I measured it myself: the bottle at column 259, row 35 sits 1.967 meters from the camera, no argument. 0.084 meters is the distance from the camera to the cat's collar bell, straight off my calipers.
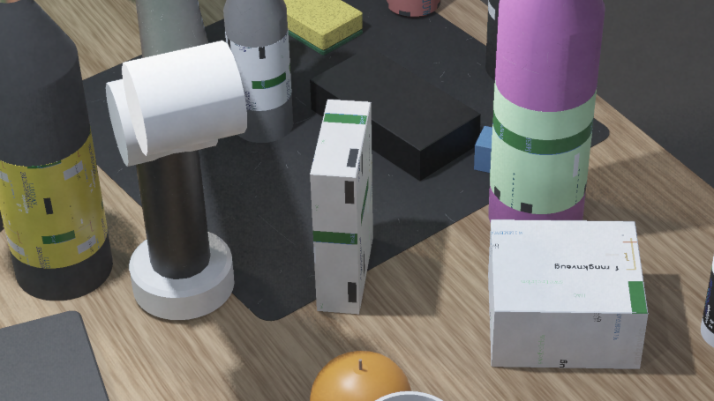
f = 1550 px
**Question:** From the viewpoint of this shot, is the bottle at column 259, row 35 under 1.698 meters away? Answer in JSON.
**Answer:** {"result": false}

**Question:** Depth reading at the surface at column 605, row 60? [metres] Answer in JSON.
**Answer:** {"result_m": 3.782}

